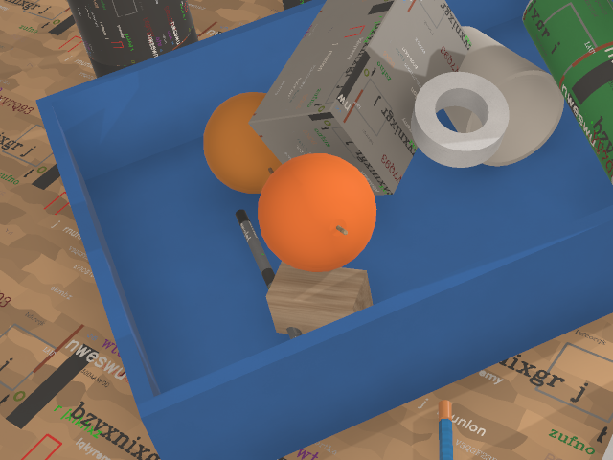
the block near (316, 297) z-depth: 566 millimetres.
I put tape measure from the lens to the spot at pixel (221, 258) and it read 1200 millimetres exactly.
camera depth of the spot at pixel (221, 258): 1200 millimetres.
